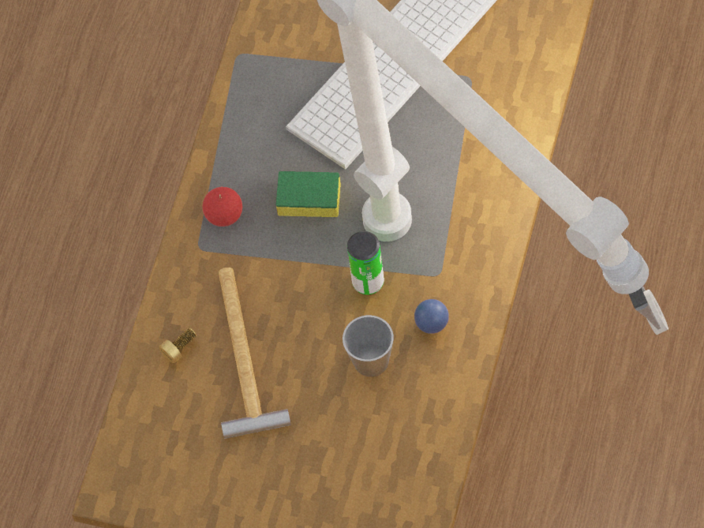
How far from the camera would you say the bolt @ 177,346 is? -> 4.94 meters
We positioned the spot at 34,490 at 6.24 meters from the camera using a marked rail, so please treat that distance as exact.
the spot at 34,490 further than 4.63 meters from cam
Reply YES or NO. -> YES
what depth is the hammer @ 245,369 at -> 5.27 meters
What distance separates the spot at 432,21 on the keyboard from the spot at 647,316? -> 1 meter
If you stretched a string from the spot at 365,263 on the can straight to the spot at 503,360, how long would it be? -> 1.12 meters
